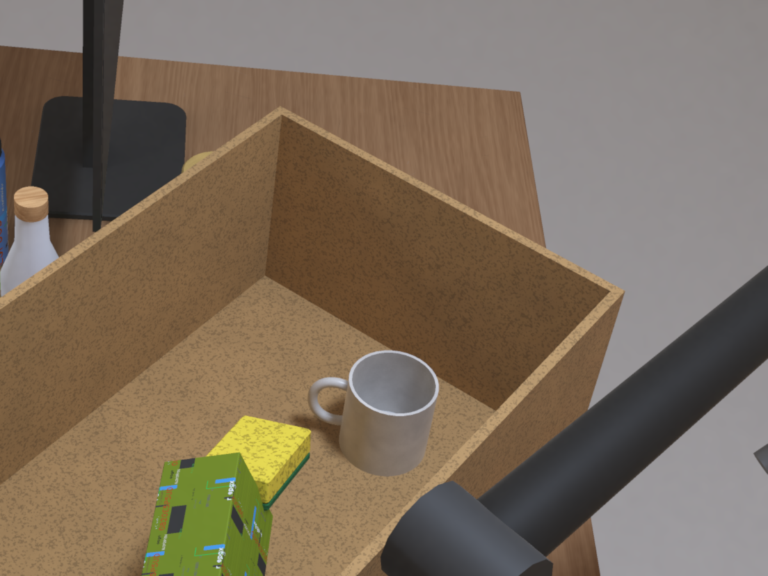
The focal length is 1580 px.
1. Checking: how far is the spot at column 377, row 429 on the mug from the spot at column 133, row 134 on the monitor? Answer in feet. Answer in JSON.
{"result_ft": 1.9}
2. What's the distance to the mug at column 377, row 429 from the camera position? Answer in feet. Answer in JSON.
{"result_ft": 4.9}
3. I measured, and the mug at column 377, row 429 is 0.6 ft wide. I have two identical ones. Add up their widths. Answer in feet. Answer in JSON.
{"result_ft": 1.2}
